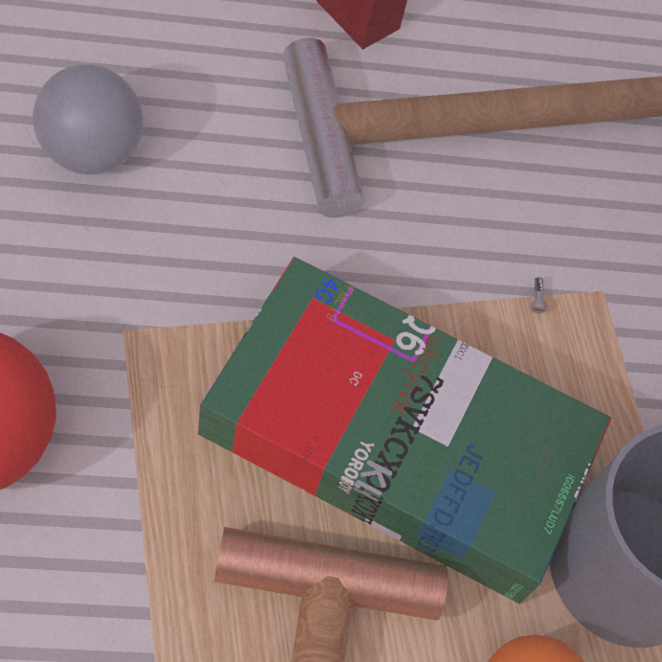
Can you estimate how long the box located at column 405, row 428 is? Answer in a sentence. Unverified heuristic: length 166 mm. The overall length of the box located at column 405, row 428 works out to 184 mm.
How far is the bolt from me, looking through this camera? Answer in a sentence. The distance between the lens and the bolt is 684 mm.
